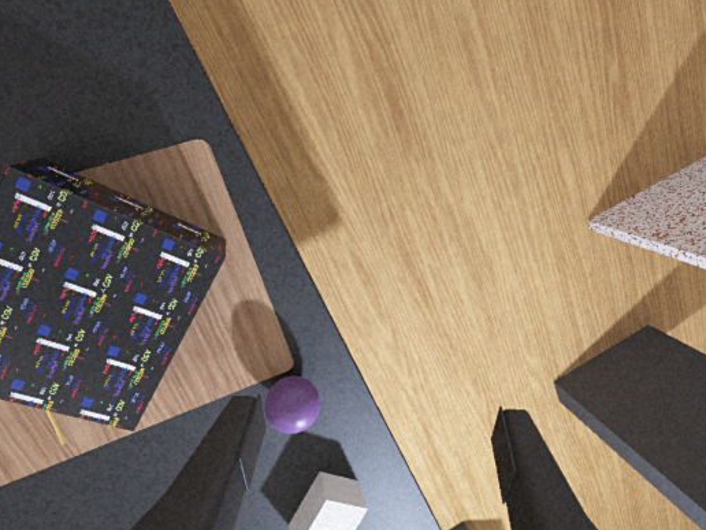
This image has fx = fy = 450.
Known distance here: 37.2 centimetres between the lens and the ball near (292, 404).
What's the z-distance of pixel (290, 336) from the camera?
40 centimetres
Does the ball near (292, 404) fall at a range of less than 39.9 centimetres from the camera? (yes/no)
yes
